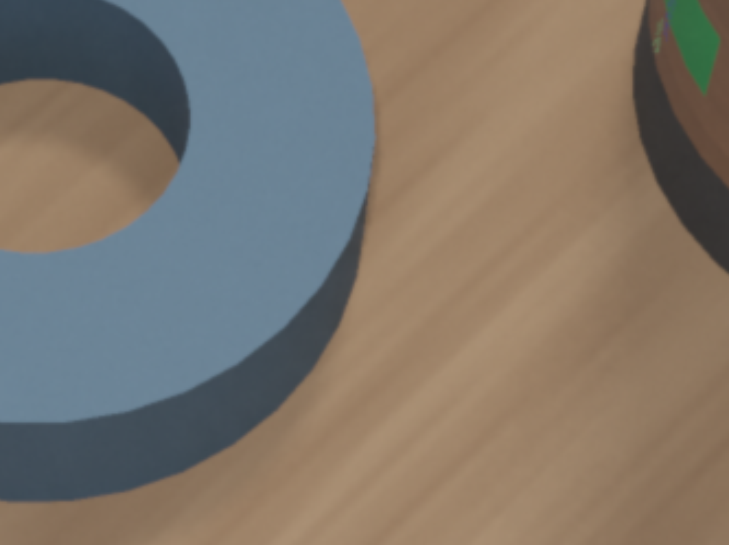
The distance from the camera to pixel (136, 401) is 34.5 centimeters.
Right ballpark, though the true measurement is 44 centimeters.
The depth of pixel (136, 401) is 44 centimeters.
